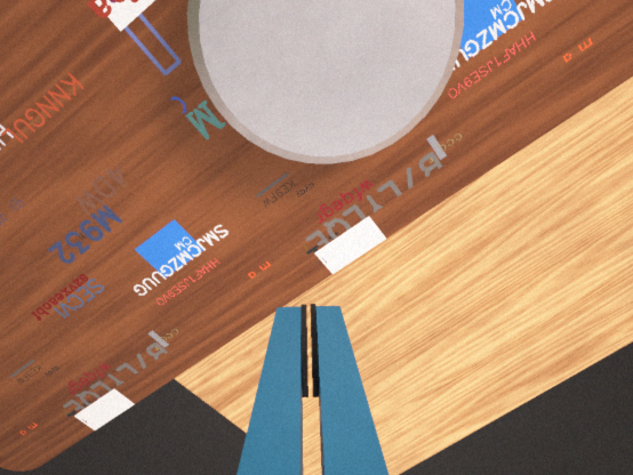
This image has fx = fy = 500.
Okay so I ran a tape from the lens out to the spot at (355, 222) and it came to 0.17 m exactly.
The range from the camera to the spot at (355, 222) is 0.17 m.
